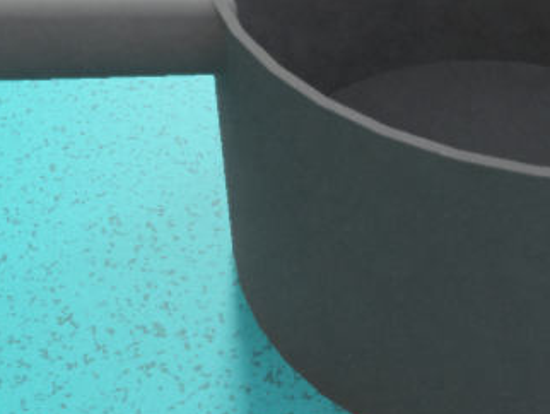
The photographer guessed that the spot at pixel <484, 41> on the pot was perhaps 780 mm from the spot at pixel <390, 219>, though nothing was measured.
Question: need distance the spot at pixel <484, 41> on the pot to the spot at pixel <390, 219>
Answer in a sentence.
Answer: My estimate is 202 mm.

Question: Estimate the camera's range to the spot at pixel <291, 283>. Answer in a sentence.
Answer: I'd say 298 mm.

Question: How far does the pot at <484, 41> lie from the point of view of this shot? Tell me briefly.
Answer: About 427 mm.

